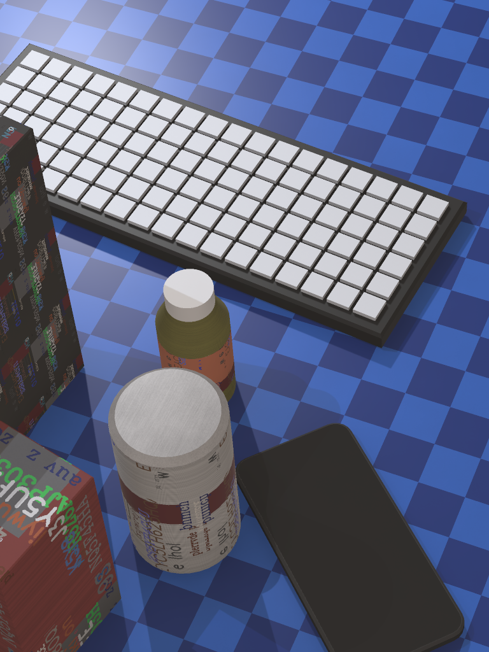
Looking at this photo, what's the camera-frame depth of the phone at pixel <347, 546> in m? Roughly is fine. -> 0.97 m
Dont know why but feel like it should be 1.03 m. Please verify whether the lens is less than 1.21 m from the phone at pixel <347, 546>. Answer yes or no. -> Yes
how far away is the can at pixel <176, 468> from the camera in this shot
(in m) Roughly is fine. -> 0.88 m
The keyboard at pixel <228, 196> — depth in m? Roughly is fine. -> 1.13 m
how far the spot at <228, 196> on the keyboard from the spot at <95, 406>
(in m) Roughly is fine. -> 0.18 m
